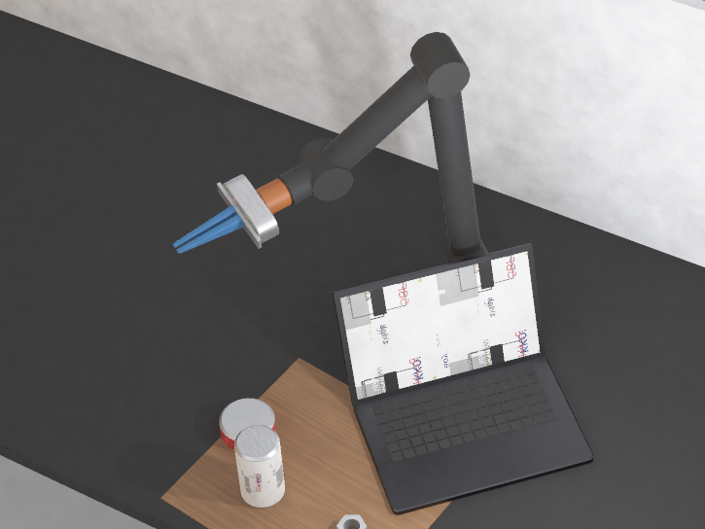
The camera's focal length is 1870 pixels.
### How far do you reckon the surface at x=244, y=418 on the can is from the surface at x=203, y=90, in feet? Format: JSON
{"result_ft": 2.6}

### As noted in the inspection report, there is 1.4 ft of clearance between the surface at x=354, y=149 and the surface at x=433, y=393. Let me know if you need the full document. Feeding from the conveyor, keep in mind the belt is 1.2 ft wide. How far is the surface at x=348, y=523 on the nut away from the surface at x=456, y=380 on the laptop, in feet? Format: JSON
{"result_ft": 1}

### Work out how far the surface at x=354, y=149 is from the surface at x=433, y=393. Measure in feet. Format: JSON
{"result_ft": 1.4}

